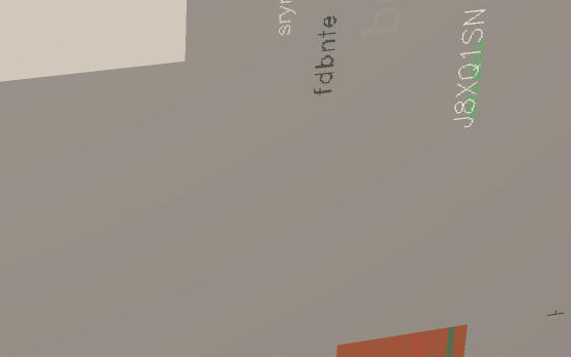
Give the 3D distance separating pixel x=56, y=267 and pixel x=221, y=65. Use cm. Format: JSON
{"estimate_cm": 4.2}
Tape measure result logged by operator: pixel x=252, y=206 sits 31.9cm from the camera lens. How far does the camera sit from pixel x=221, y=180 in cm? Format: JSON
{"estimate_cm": 31.4}
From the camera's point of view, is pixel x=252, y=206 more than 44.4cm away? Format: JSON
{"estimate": false}
